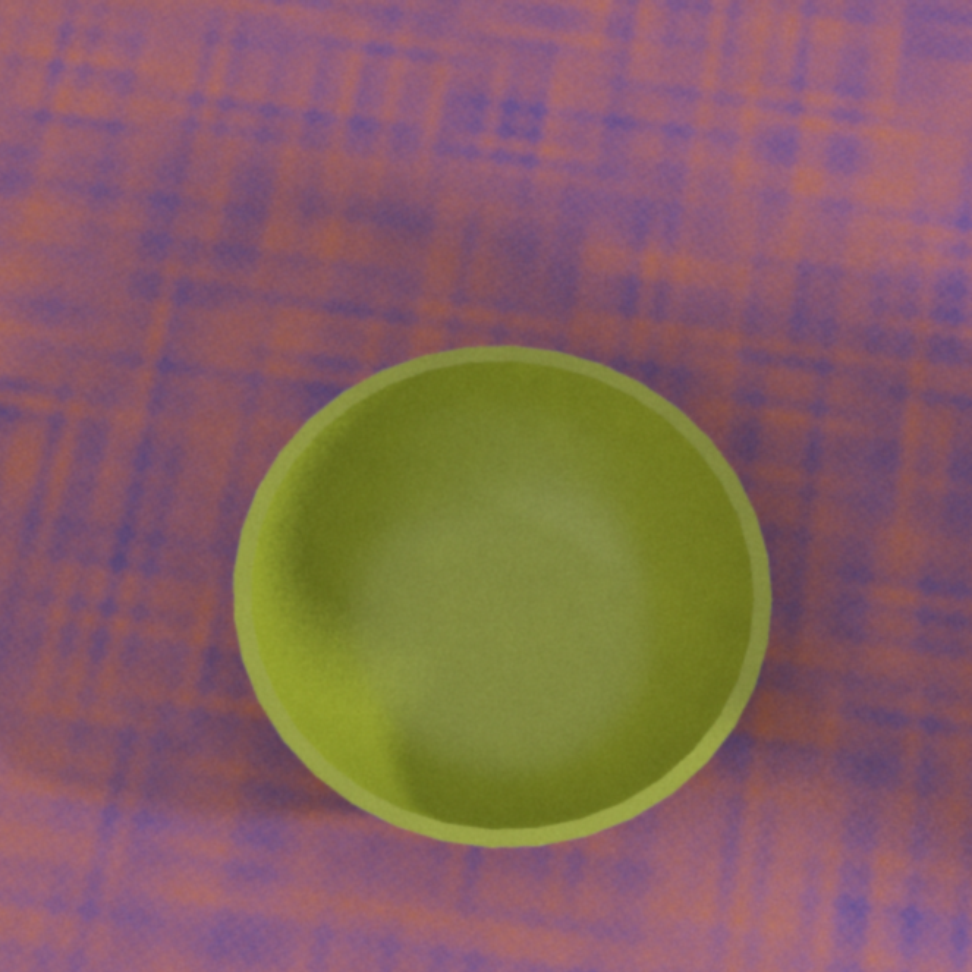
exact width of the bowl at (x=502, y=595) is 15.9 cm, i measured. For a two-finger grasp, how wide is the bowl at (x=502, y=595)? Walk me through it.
Physical size = 15.9 cm (as stated)
No estimate is needed, so the answer is 15.9 cm.
